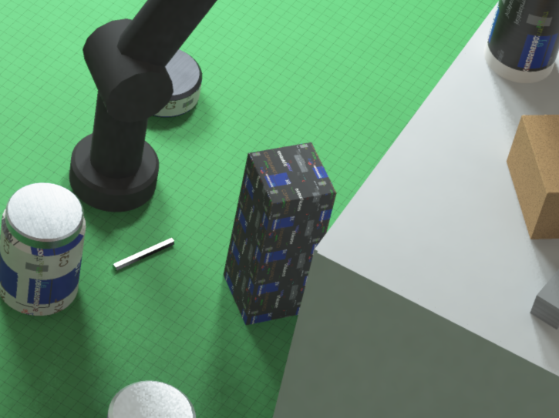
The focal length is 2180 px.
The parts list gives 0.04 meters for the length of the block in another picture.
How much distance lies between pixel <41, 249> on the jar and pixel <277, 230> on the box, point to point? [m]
0.23 meters.
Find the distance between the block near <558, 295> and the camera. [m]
1.8 meters.
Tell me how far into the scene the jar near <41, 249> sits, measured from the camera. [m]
2.12 meters.
